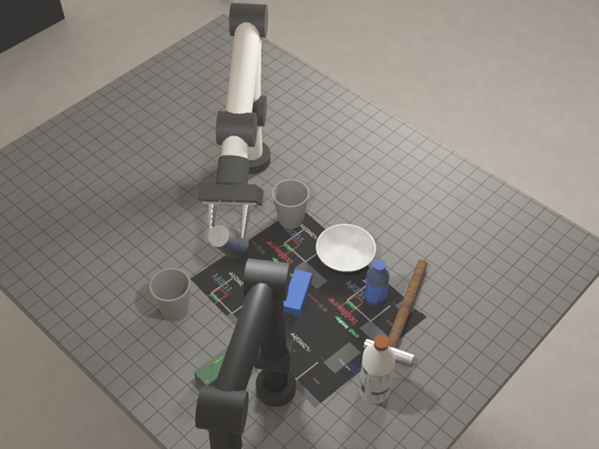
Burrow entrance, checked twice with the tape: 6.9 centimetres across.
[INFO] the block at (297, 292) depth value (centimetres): 187
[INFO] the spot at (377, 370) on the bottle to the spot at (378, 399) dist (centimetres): 12
